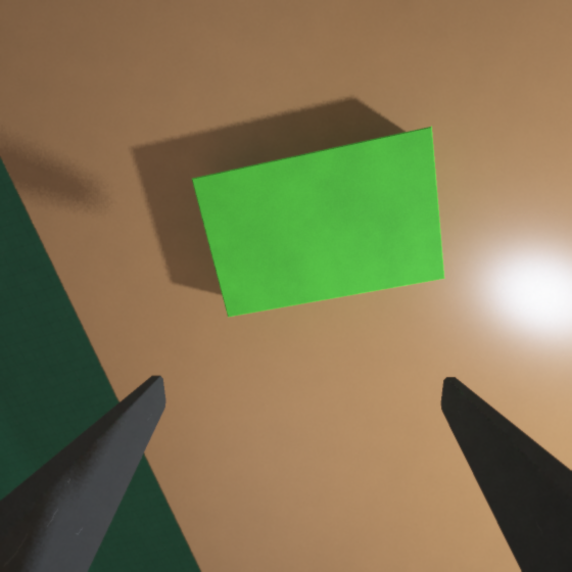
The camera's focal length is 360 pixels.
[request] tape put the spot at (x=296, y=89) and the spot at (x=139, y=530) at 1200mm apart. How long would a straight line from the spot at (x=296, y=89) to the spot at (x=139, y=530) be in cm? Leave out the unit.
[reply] 120
